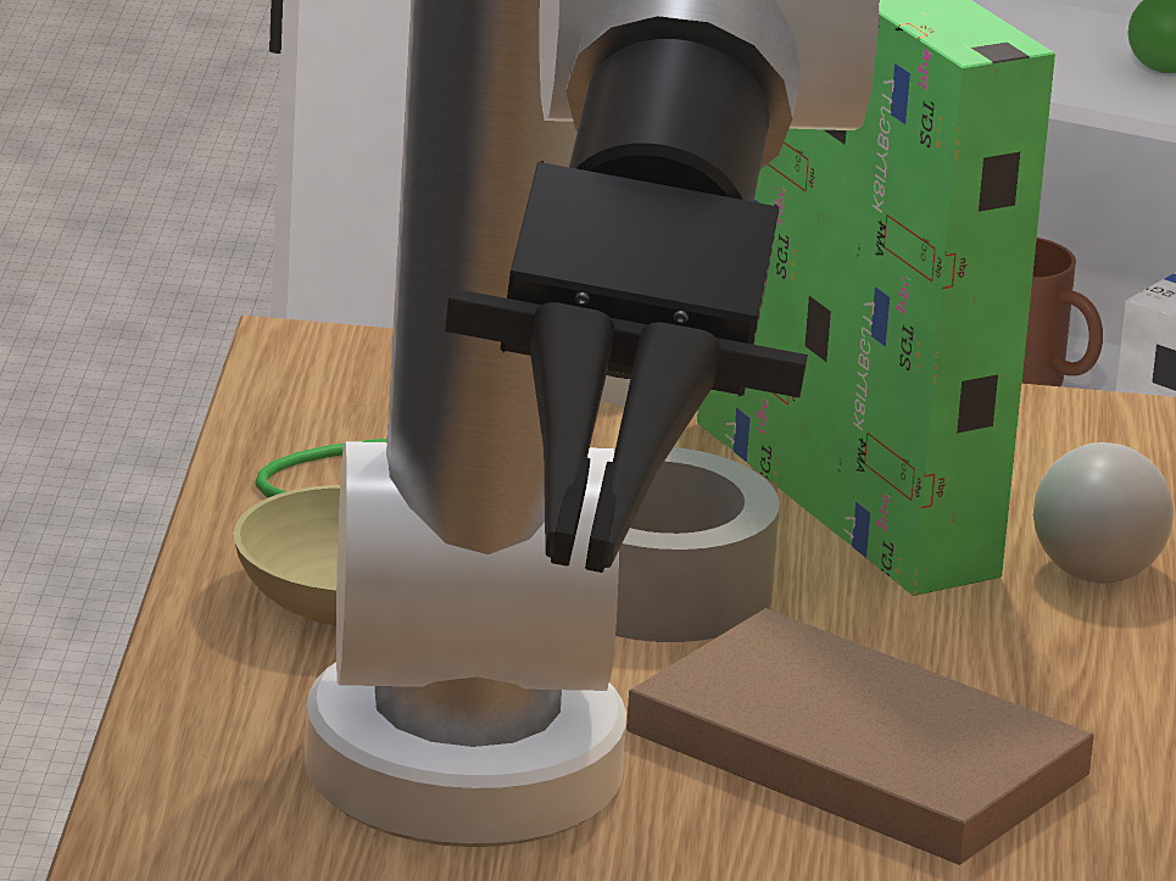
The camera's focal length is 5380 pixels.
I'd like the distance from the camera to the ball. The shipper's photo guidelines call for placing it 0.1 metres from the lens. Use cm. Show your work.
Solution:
Physical span ~ 6.6 cm
Endpoints: (1034, 513), (1172, 513)
Span in pixels = 1172 - 1034 = 138 px
Depth = focal length * physical span / span in pixels = 5380 * 6.6 / 138 = 257.3 cm
